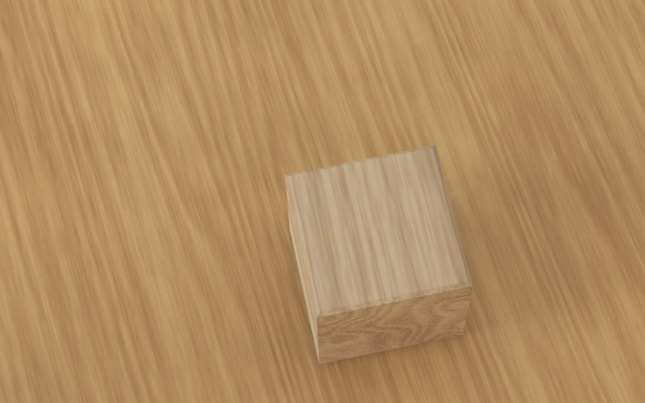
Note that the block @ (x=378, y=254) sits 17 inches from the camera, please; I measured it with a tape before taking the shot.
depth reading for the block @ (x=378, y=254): 17 inches
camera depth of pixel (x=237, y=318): 18.5 inches
